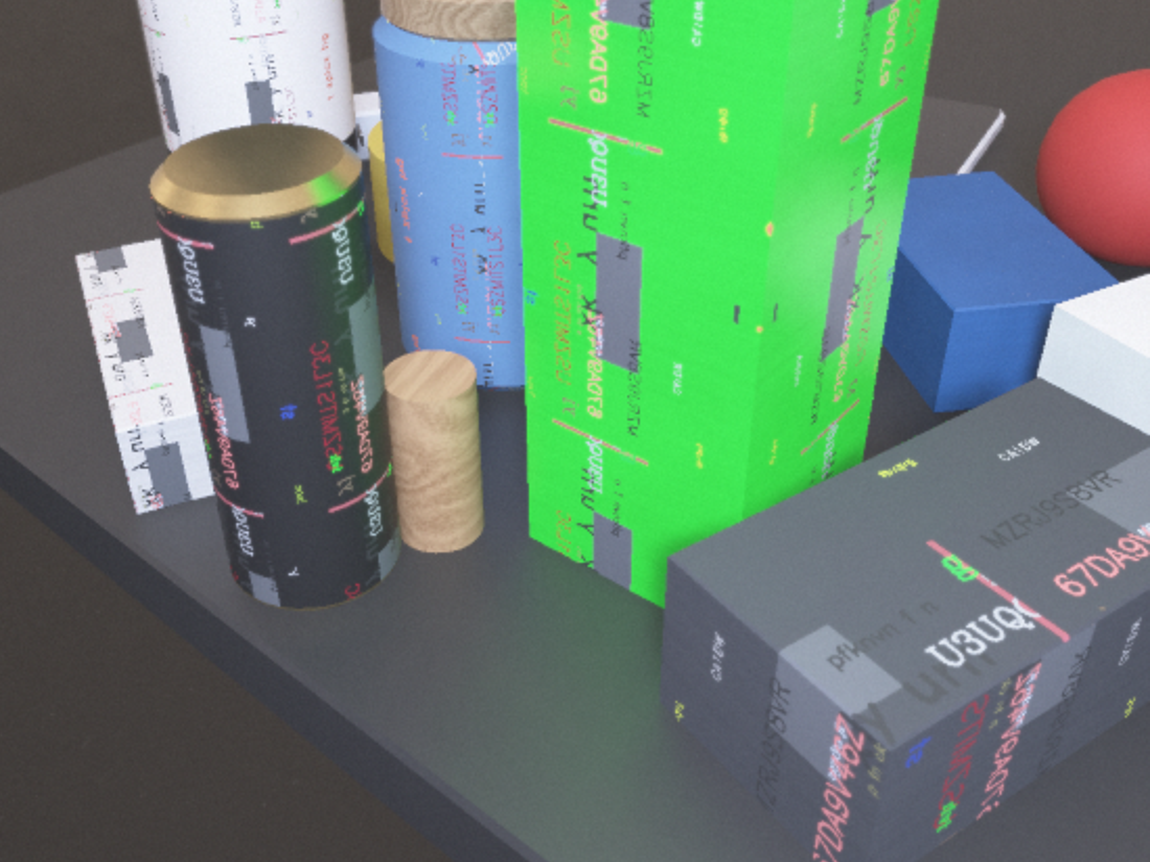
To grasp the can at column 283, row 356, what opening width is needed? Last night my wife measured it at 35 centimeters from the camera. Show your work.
Distance from the camera ≈ 35.0 cm (your figure)
Opposite edges: (193, 386), (379, 346)
Size in the image = sqrt((379 - 193)^2 + (386 - 346)^2) = 190 px
Focal length ≈ 1220 px
Actual size = distance from the camera * size in the image / focal length = 35.0 * 190 / 1220 = 5.5 cm
